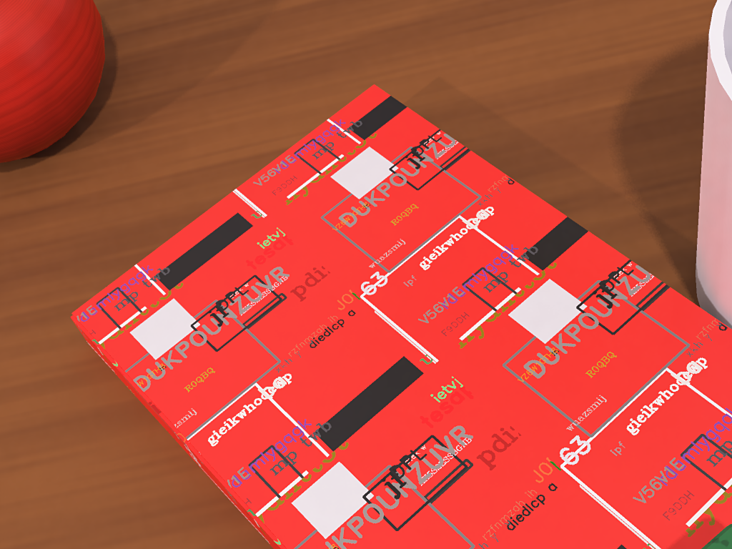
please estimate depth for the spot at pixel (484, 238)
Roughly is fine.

34cm

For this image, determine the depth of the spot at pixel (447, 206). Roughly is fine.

35cm

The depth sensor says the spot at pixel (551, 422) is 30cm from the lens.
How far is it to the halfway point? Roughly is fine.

15cm

